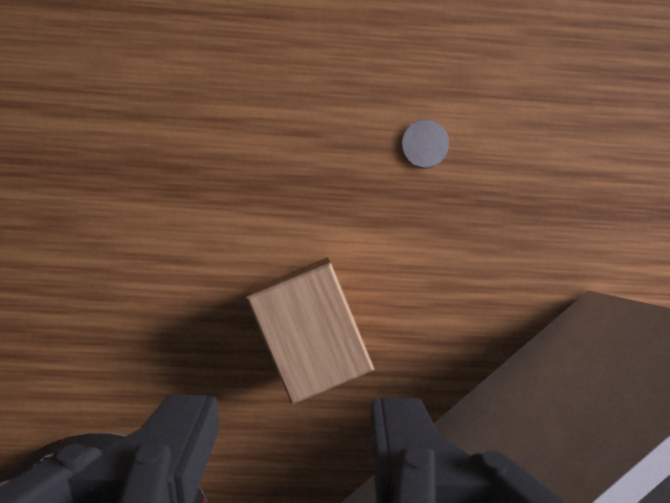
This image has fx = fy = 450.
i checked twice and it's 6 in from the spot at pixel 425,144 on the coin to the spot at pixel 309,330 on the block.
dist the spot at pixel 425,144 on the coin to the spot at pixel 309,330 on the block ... 6 in.
